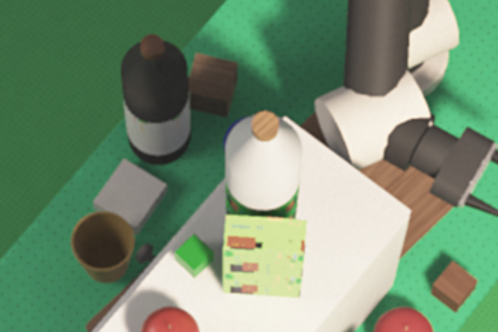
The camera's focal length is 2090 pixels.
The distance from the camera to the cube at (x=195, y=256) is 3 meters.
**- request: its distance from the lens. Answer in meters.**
3 meters

